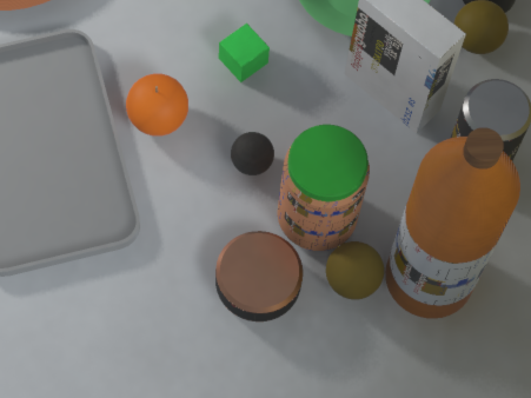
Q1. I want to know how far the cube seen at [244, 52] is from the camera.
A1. roughly 159 centimeters

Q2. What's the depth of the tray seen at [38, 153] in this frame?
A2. roughly 158 centimeters

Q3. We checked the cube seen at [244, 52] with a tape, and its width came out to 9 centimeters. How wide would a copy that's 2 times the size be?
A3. 18 centimeters

